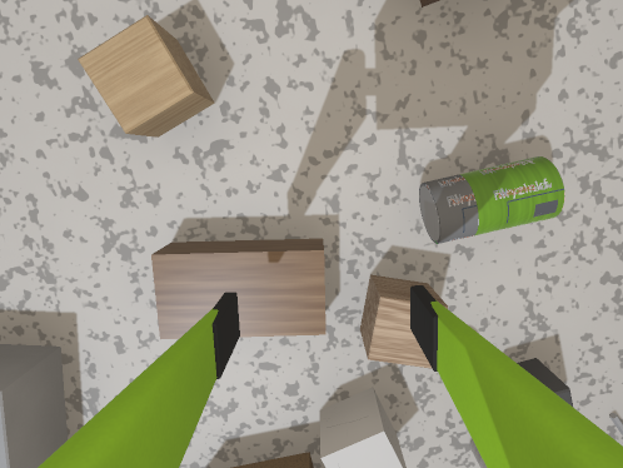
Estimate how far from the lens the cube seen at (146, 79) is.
0.159 m
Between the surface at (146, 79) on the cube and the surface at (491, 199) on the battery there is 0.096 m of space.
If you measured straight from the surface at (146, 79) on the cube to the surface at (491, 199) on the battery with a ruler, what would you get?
0.096 m
